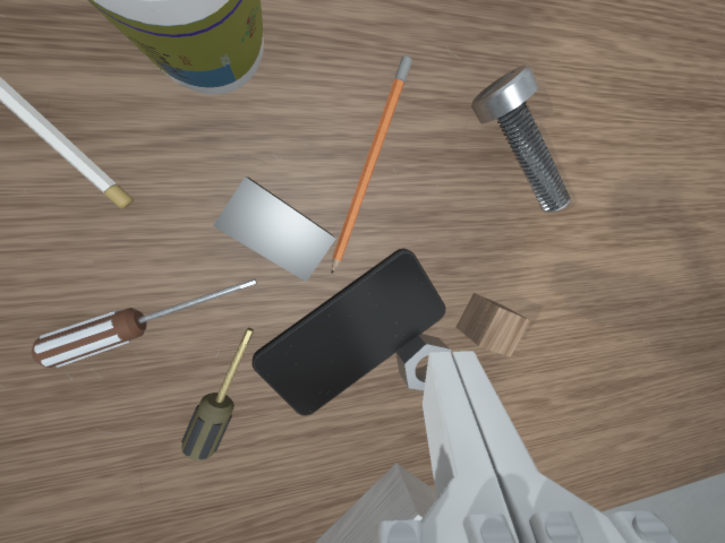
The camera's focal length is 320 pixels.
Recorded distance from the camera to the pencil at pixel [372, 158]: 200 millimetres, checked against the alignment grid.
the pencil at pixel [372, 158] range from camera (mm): 200
